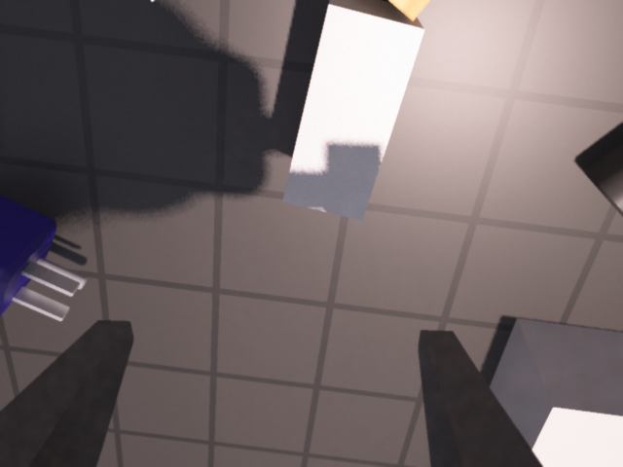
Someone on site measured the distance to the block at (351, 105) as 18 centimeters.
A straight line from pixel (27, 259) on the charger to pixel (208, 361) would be 11 centimeters long.
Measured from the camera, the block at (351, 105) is 18 centimeters away.
